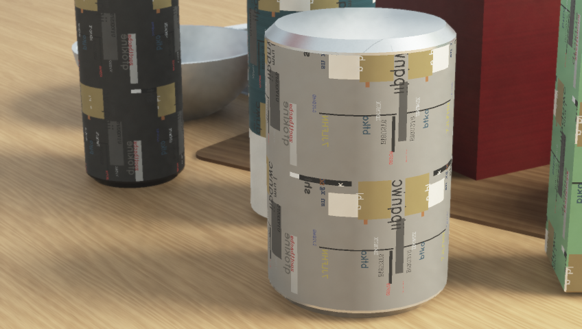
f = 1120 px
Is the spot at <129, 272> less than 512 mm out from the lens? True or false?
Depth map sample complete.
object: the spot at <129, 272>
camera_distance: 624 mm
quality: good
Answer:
False
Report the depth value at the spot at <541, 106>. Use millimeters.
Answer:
774 mm.
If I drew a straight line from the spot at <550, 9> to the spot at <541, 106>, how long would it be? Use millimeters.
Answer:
Straight line: 67 mm.
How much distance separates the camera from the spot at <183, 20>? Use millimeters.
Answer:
1343 mm from the camera.
